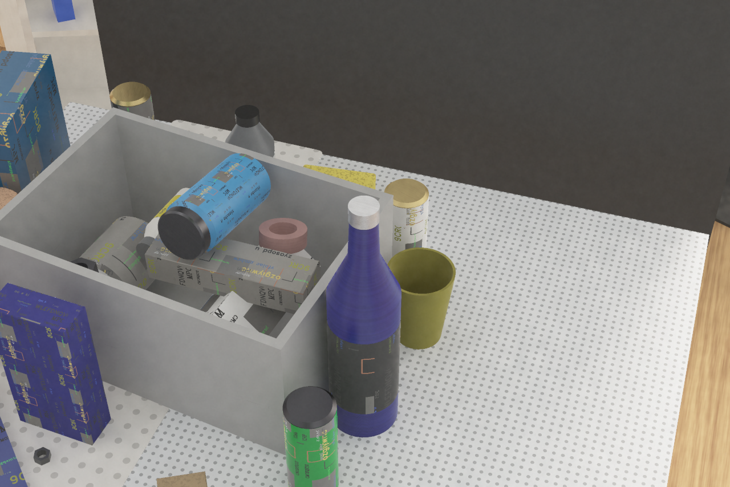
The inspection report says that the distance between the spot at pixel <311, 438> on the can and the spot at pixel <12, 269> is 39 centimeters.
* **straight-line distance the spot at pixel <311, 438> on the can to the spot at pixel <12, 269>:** 39 centimeters
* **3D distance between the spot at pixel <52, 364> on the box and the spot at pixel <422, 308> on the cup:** 40 centimeters
